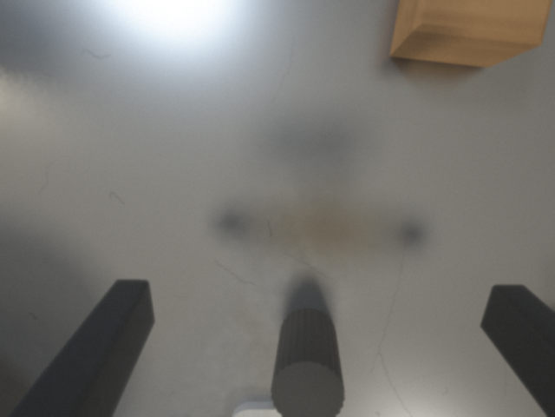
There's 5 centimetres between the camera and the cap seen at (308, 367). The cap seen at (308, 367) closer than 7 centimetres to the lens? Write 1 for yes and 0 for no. 1
